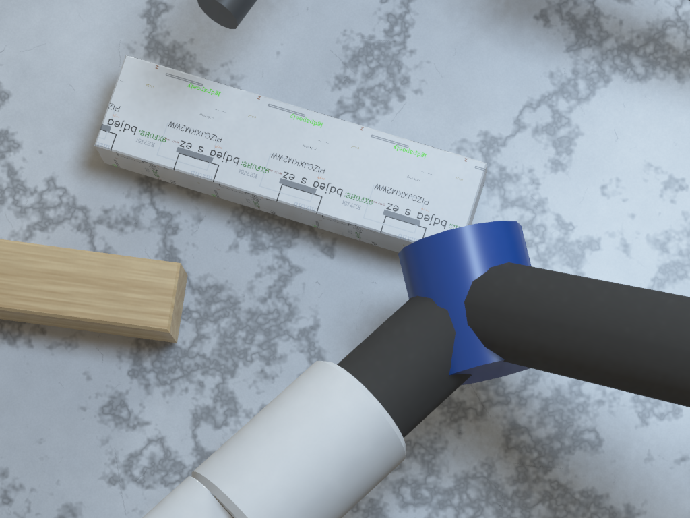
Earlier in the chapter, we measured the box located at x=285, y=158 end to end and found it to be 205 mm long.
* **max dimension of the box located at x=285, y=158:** 205 mm
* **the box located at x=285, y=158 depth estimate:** 1208 mm
